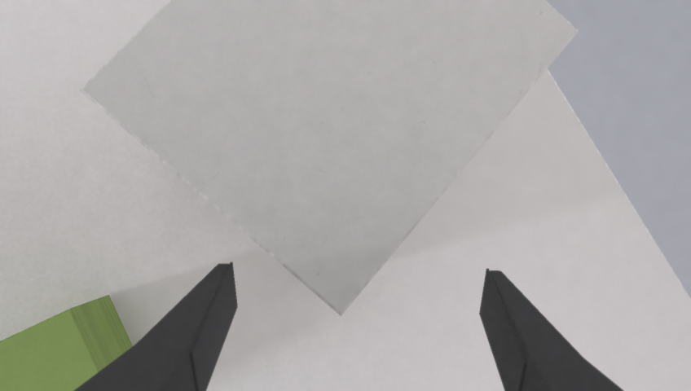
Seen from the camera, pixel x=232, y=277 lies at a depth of 12.4 centimetres.
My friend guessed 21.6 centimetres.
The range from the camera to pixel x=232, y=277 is 12.4 centimetres.
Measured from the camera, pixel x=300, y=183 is 12.1 centimetres away.
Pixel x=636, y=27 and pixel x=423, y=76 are 131.8 centimetres apart.
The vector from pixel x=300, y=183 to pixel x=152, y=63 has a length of 4.7 centimetres.
